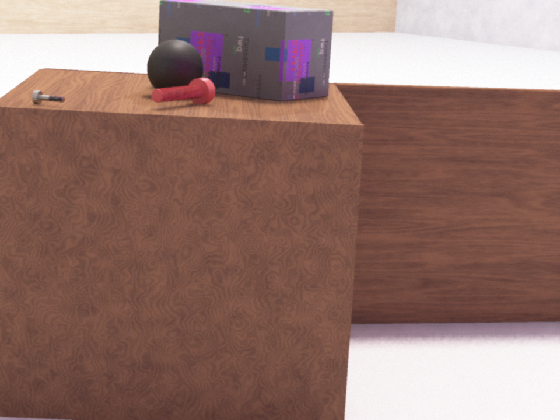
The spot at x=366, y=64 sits 410.9 centimetres from the camera.
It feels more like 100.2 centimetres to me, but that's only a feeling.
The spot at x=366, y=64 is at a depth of 410.9 centimetres.
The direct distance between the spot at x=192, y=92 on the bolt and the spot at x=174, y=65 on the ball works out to 4.3 centimetres.
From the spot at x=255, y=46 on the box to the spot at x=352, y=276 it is 21.2 centimetres.
